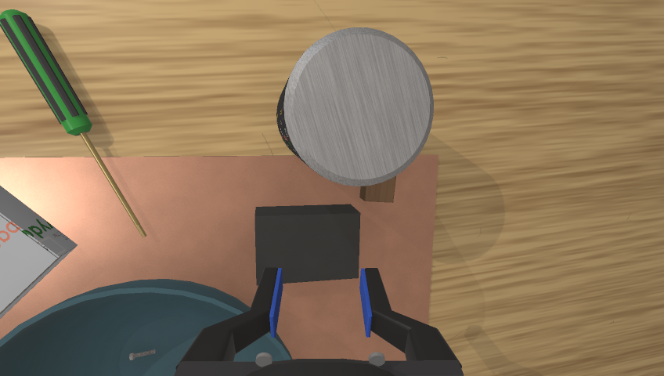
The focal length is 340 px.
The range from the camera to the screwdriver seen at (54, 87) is 21.4 centimeters.
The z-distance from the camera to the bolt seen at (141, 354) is 26.2 centimeters.
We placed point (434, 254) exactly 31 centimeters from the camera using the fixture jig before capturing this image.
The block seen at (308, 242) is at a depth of 25 centimeters.
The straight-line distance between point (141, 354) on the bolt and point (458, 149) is 30.7 centimeters.
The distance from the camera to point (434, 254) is 31 centimeters.
